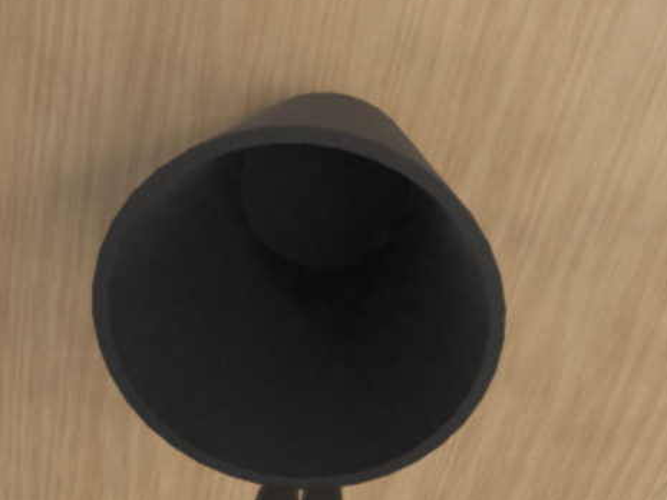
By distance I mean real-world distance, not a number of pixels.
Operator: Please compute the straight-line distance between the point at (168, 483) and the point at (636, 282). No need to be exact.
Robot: 17 cm
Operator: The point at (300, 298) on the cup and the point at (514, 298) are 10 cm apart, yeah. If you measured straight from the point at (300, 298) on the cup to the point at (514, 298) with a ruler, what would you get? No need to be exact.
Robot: 10 cm
